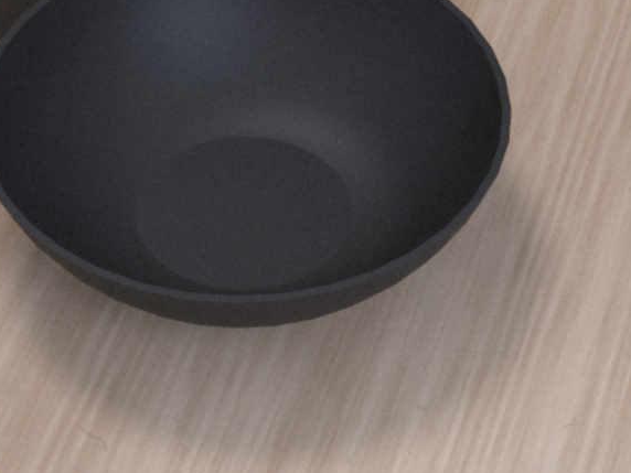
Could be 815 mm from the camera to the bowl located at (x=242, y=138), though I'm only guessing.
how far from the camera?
1027 mm.

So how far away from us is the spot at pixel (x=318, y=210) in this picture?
1003 mm.

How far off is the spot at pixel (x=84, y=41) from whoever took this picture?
1018 mm.

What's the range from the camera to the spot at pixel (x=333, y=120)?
1028 mm.

